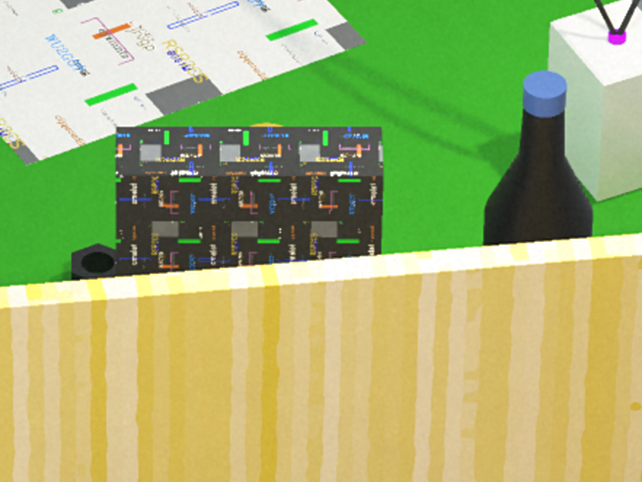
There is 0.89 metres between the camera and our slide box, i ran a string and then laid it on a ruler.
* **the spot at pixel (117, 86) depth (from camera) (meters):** 5.14
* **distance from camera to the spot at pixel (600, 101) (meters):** 4.98
